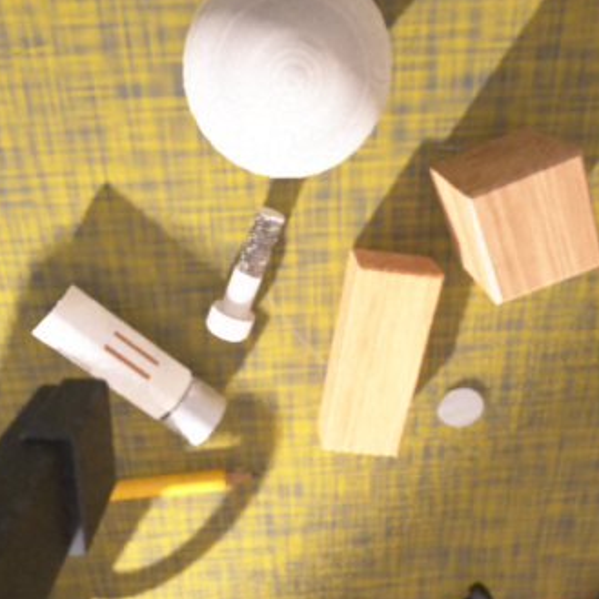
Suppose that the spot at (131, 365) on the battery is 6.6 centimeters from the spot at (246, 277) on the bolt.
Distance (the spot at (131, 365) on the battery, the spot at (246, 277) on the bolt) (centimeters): 6.6
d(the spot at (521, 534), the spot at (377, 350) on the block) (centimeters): 17.2
